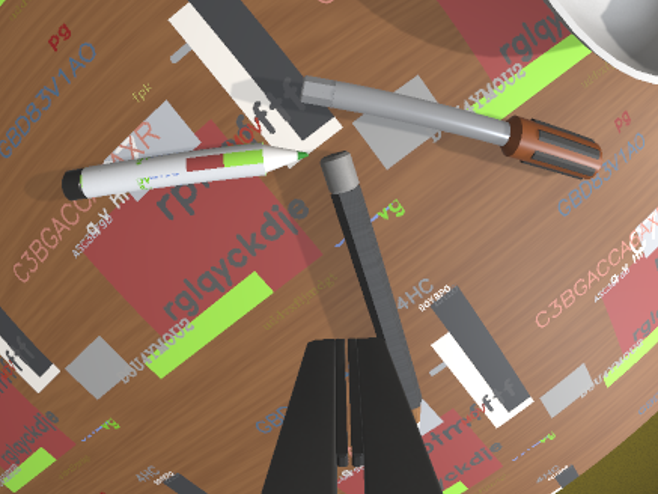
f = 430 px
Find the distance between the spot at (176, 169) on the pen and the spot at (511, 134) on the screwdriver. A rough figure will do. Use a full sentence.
Measured point to point, the spot at (176, 169) on the pen and the spot at (511, 134) on the screwdriver are 4 in apart.
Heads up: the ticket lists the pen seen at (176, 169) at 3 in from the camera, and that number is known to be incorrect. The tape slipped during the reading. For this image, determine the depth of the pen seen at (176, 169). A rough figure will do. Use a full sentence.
The pen seen at (176, 169) has a depth from the camera of 5 in.
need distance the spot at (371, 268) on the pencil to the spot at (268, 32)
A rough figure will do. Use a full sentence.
The Euclidean distance from the spot at (371, 268) on the pencil to the spot at (268, 32) measures 3 in.
